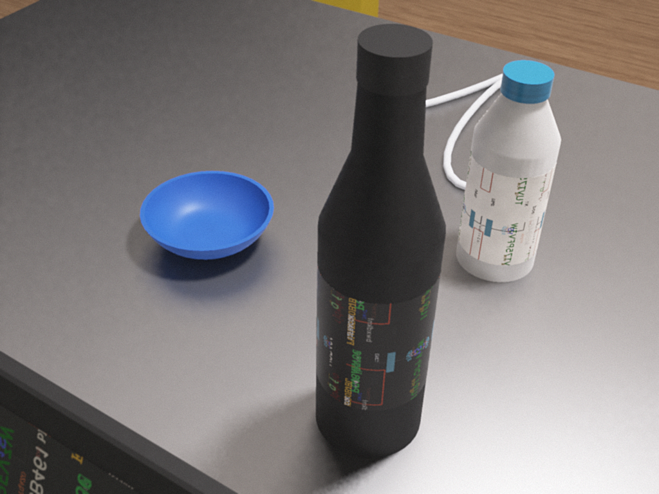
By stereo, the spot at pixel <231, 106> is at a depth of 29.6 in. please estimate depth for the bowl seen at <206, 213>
24.6 in.
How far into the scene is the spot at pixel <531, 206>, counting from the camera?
21.3 in.
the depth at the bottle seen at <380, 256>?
14.8 in.
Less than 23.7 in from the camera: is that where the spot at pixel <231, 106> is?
No.
